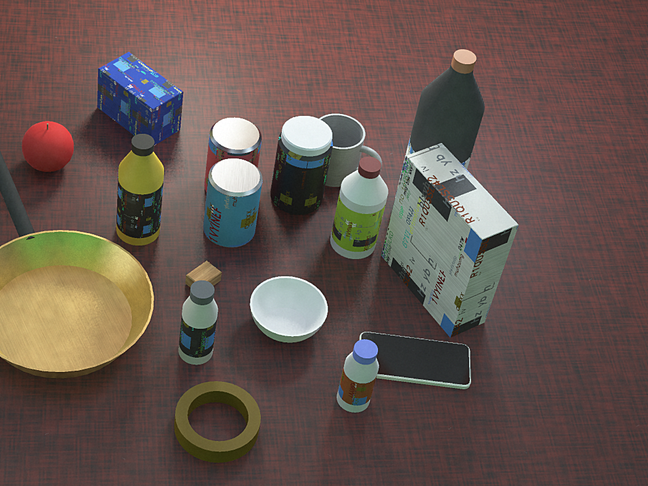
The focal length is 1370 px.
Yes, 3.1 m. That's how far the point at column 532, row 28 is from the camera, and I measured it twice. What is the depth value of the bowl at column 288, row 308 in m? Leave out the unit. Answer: 2.4
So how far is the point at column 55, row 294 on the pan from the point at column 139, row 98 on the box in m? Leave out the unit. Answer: 0.4
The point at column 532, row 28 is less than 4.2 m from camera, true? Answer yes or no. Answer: yes
